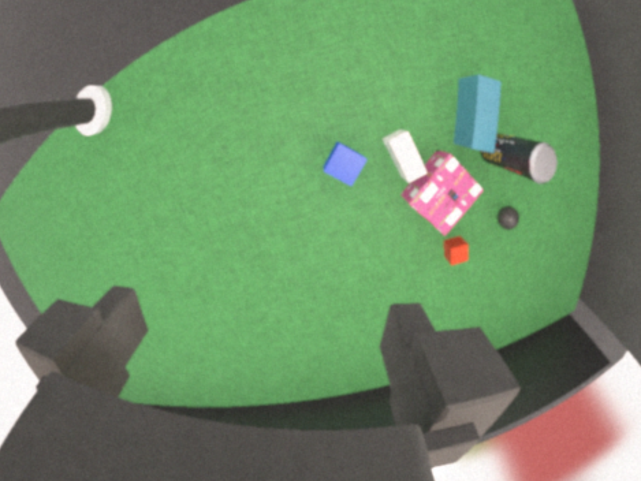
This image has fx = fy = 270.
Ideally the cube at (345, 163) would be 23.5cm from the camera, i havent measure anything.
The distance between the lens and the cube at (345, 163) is 34.8cm.
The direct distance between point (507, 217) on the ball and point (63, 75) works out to 224.2cm.
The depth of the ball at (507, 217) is 38.5cm.
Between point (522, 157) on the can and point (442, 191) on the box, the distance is 12.7cm.
